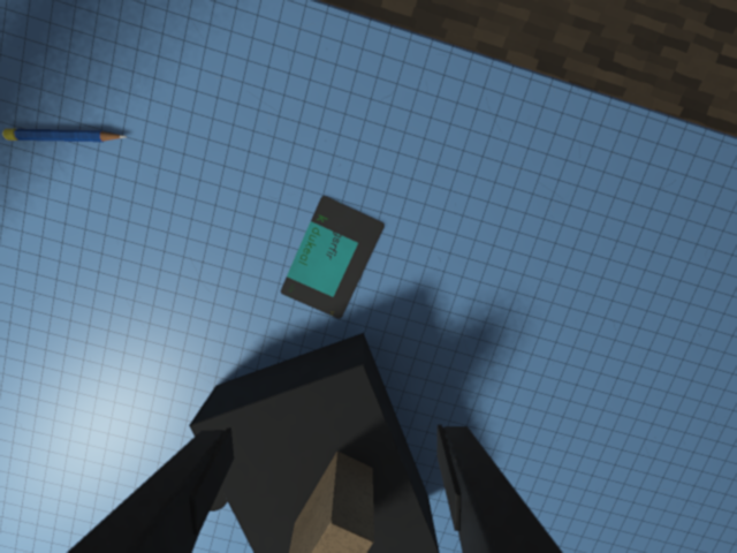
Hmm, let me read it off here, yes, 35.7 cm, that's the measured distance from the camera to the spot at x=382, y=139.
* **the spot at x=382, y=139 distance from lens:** 35.7 cm.
